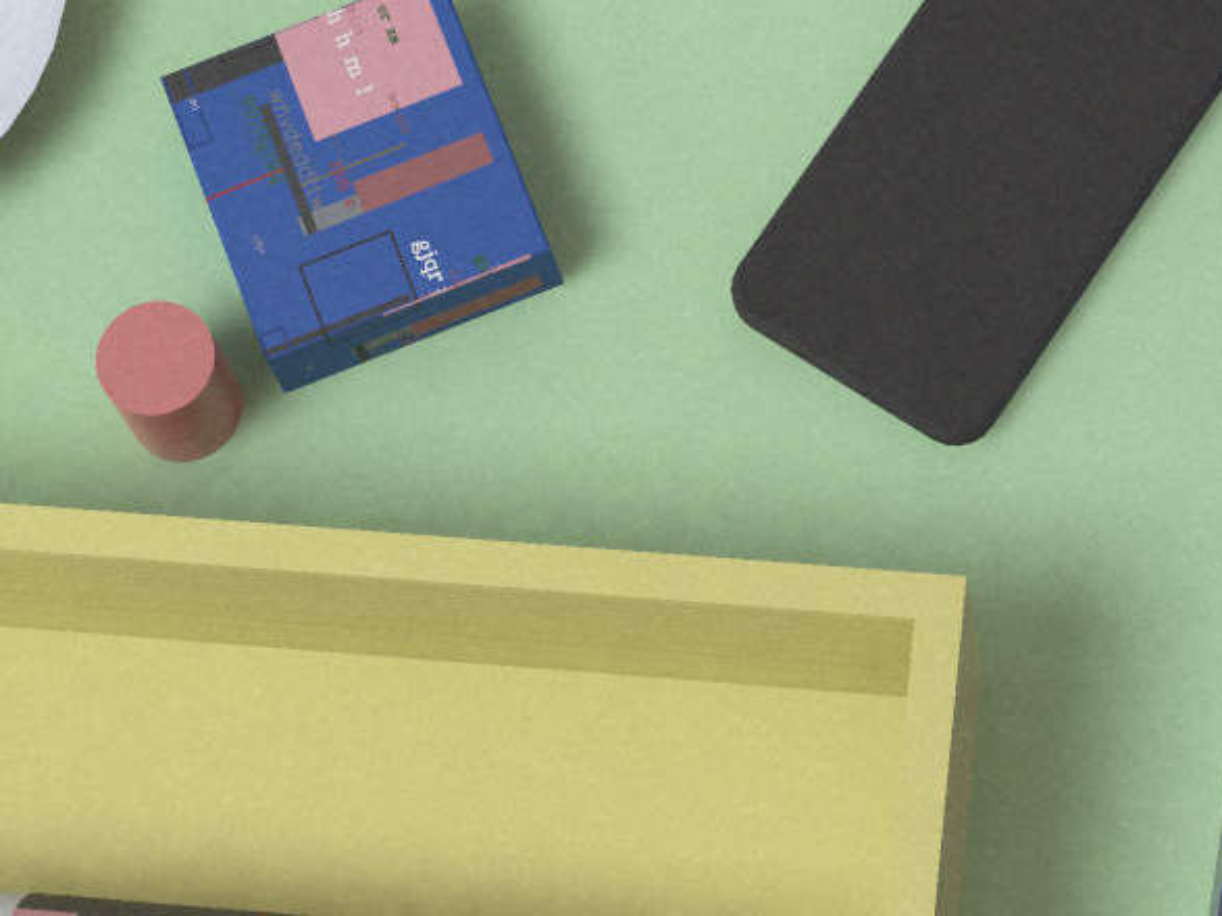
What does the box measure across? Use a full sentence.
The width across the box works out to 7 cm.
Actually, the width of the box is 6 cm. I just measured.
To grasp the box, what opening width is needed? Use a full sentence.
The span of the box from edge to edge is 6 cm.
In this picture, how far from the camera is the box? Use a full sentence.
Seen from the camera, the box lies at a depth of 106 cm.
